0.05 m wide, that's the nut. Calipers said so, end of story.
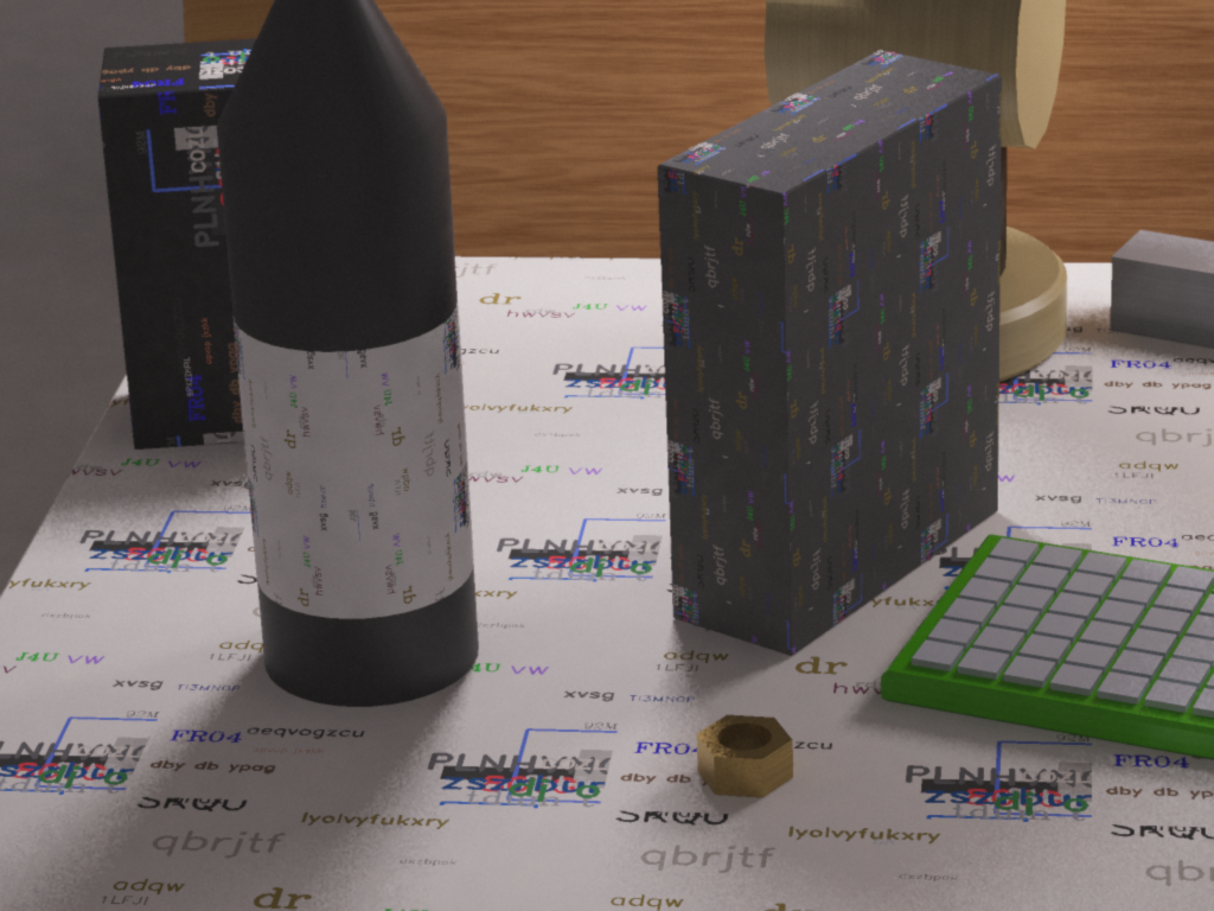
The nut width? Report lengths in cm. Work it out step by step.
Real size = 5.0 cm (given)
So the width is 5.0 cm.
